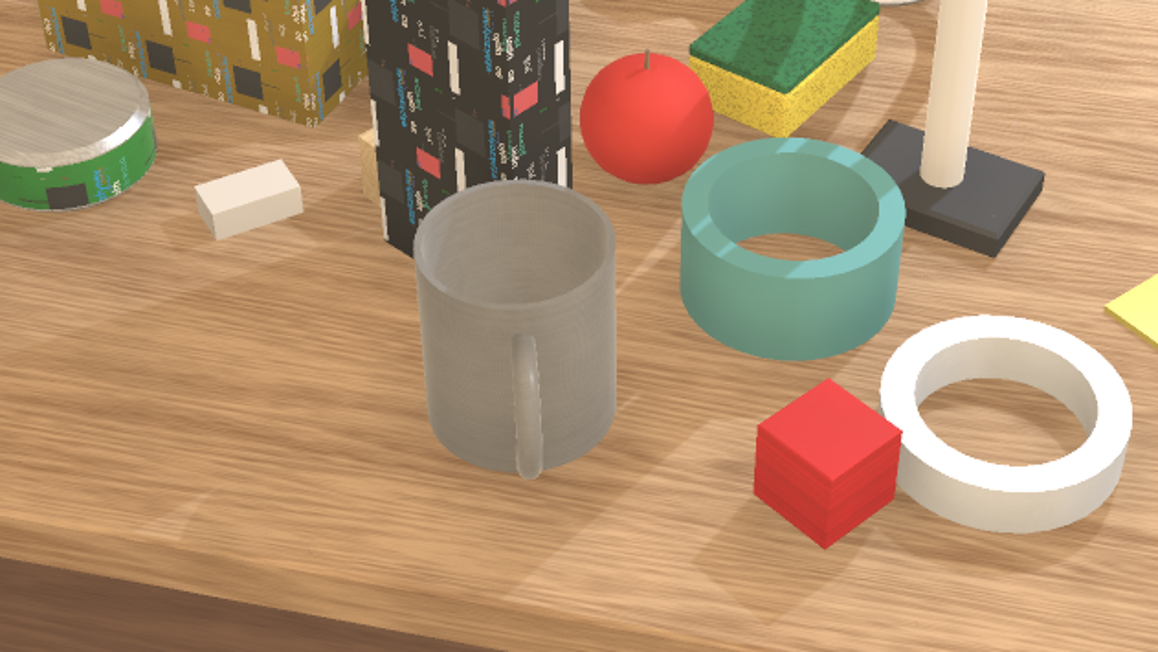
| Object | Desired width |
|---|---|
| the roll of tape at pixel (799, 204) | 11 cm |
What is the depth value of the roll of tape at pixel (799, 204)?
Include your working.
True size ~ 9.5 cm
Endpoints: (682, 238), (899, 259)
Apparent size = sqrt((899 - 682)**2 + (259 - 238)**2) = 218 px
Focal length ~ 2030 px
Distance from the camera = focal length * true size / apparent size = 2030 * 9.5 / 218 = 88.5 cm
